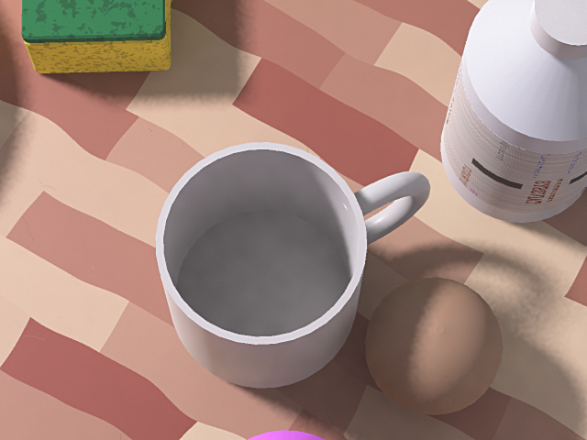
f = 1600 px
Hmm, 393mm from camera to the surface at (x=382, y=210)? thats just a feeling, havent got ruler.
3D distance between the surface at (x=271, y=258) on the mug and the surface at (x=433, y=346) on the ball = 97mm
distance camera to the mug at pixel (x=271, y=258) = 698mm
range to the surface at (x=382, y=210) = 709mm
